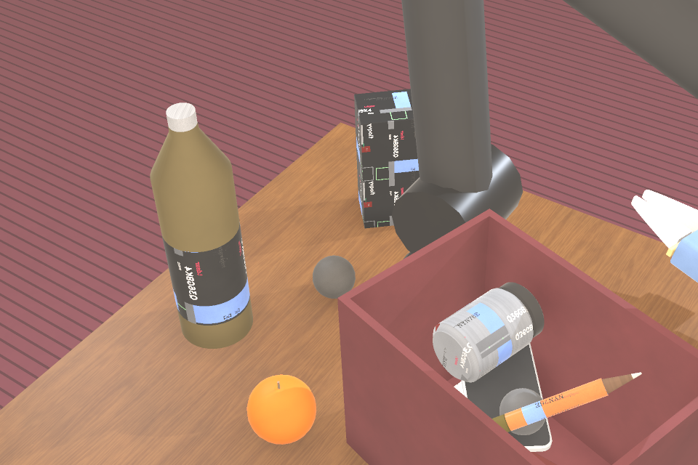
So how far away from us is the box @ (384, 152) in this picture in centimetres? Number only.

130.9

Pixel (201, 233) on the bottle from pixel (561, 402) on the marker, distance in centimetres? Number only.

42.9

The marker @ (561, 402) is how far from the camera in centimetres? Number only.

90.9

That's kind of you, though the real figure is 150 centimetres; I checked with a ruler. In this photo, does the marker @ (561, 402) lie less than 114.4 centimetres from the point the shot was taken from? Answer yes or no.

No

